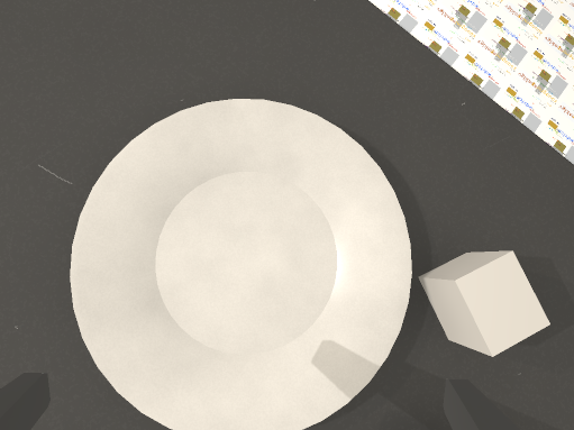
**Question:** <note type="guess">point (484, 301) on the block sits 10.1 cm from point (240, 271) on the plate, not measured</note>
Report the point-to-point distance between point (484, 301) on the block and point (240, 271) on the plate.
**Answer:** around 10.9 cm

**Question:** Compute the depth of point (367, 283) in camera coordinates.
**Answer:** around 20.5 cm

